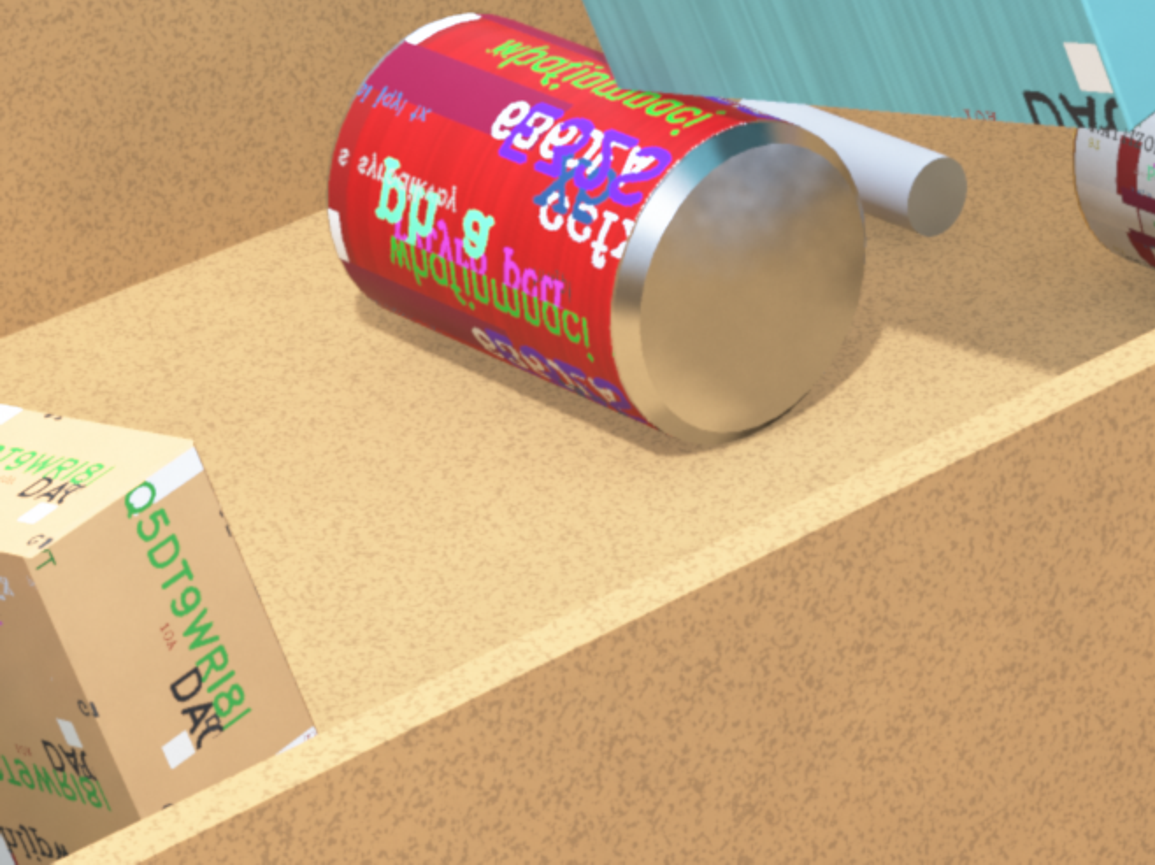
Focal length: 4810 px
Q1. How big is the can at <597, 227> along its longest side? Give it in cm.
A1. Roughly 12.6cm

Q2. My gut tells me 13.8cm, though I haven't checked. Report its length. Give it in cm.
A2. Roughly 12.6cm

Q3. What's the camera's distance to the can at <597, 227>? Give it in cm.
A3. Roughly 103.8cm

